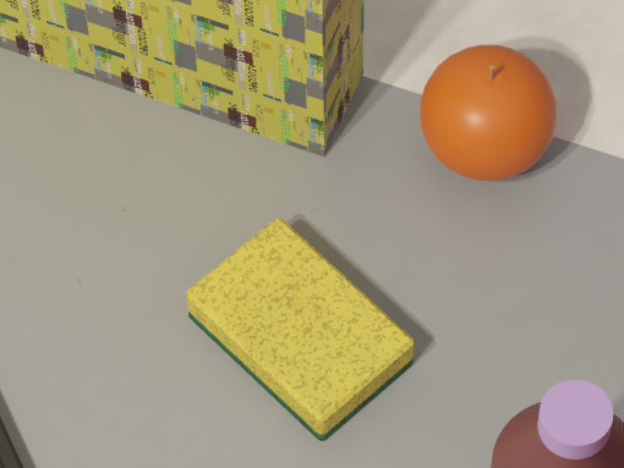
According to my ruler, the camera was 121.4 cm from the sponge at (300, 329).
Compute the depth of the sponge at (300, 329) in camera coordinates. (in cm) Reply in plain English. The depth is 121.4 cm.
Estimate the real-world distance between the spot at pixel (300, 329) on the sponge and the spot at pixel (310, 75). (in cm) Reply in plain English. Straight line: 10.9 cm.
